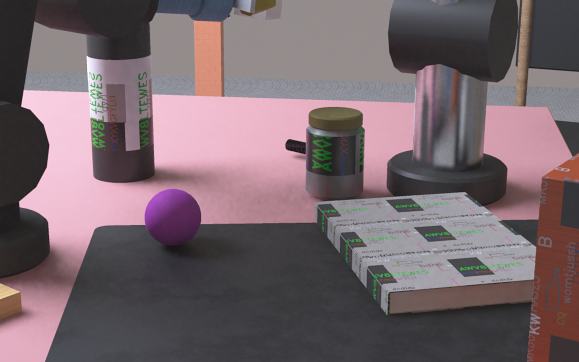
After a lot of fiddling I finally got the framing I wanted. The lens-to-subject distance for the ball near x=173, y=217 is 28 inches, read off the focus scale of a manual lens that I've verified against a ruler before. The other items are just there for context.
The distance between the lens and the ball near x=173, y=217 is 28 inches.
